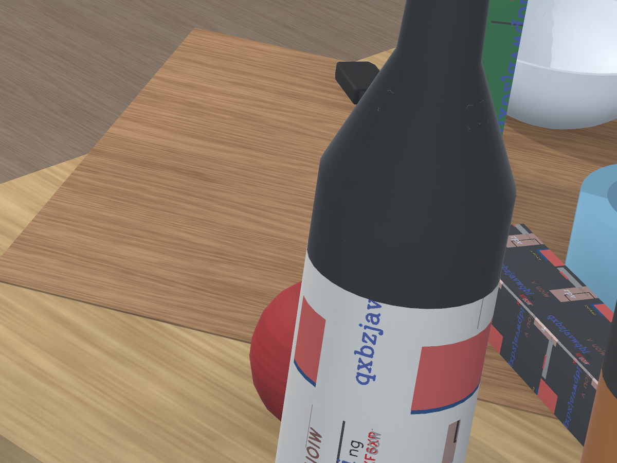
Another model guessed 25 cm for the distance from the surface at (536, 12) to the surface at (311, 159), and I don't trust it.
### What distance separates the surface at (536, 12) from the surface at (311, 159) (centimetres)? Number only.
22.6

